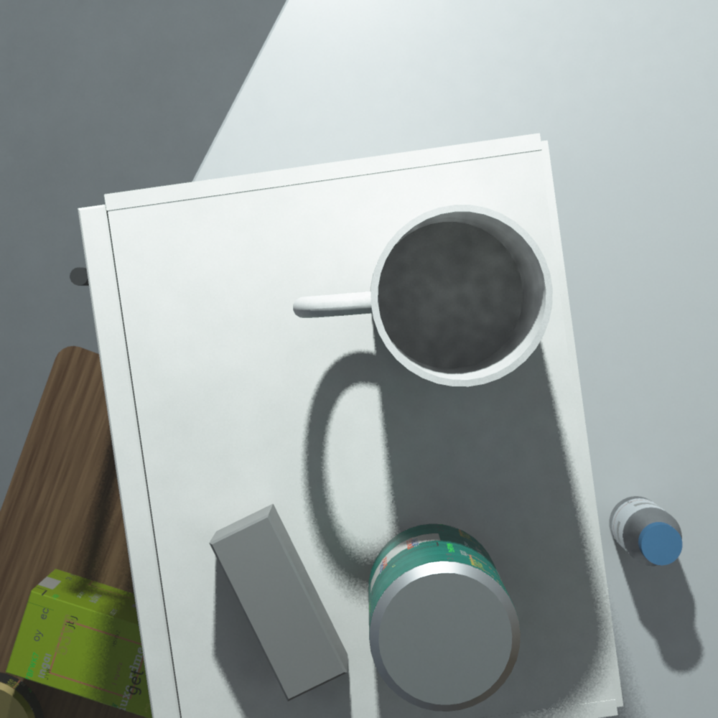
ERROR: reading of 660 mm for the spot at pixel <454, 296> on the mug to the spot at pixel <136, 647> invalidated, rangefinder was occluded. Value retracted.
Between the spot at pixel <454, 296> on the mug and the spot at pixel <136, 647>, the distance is 500 mm.
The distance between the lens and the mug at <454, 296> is 802 mm.
